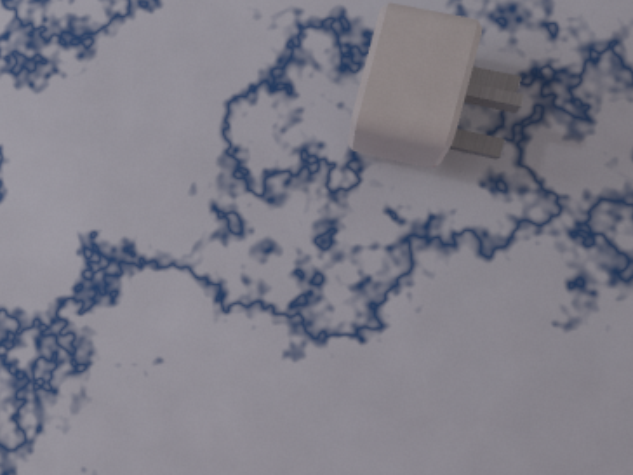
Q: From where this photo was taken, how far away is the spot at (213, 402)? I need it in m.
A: roughly 0.33 metres
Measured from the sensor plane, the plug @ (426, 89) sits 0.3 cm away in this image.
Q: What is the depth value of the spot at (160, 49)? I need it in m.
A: roughly 0.35 metres
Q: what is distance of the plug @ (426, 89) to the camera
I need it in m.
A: About 0.3 metres, going by the photo. Is 0.3 cm a typo?
